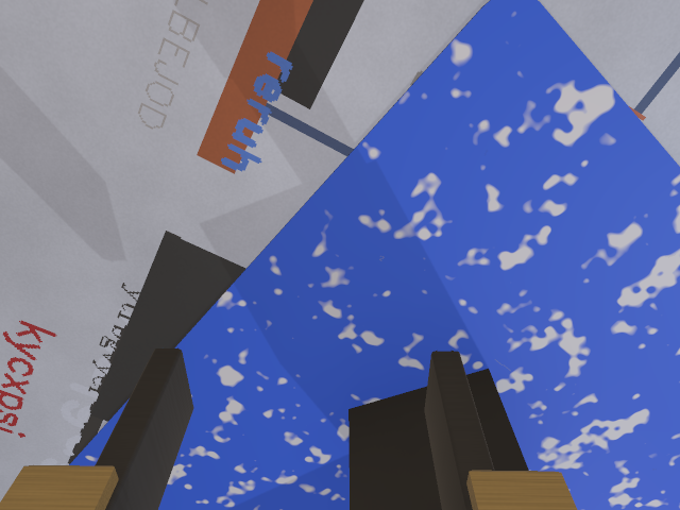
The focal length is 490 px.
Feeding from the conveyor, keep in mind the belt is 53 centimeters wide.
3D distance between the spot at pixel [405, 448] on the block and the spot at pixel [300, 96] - 11 centimeters
